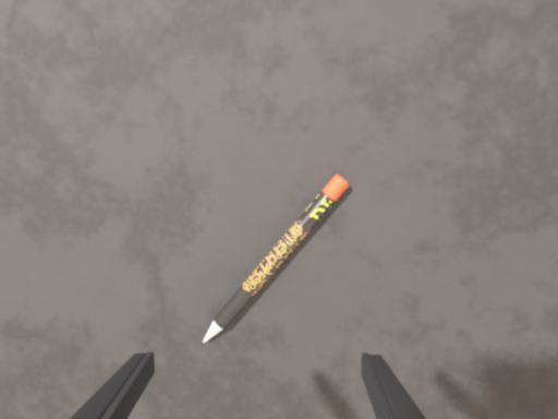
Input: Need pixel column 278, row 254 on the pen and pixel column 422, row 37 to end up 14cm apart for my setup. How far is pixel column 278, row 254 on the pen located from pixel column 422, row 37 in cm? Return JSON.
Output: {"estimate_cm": 15.9}
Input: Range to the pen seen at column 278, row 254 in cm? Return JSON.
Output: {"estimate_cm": 24.7}
